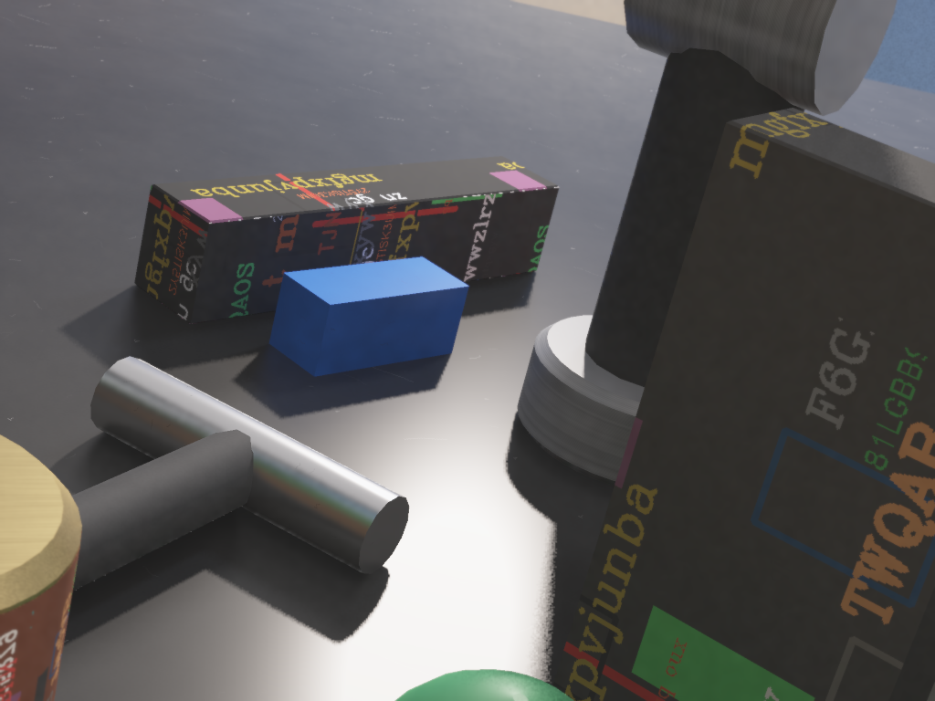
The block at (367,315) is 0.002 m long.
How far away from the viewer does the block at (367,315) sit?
0.661 m
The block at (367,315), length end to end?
I think there's been a mix-up: it looks like 0.079 m, not 0.002 m.
